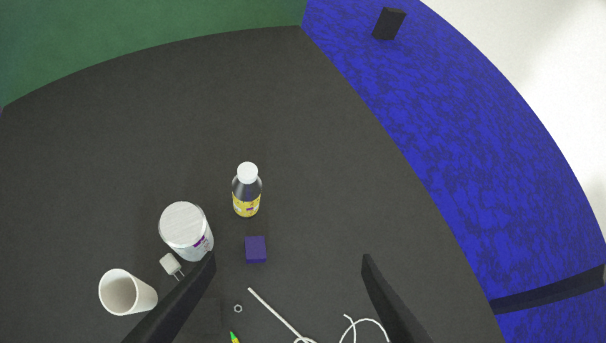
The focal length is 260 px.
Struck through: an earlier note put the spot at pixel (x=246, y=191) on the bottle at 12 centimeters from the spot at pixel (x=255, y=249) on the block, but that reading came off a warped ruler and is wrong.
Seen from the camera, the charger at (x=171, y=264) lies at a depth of 38 centimeters.
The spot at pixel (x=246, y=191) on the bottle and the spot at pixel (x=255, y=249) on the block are 10 centimeters apart.
